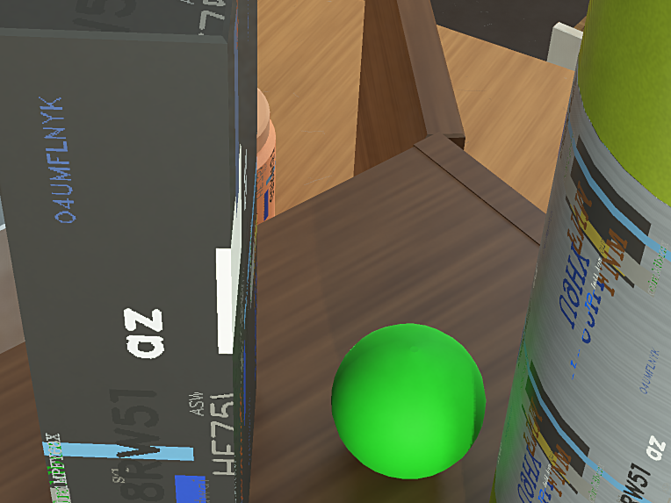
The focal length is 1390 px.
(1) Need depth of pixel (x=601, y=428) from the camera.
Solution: ~25.2 cm
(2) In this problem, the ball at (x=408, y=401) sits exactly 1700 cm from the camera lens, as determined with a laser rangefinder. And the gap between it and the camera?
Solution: About 33.9 cm, going by the photo. Is 1700 cm a typo?
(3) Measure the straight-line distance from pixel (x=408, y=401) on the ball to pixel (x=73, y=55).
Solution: ~16.3 cm
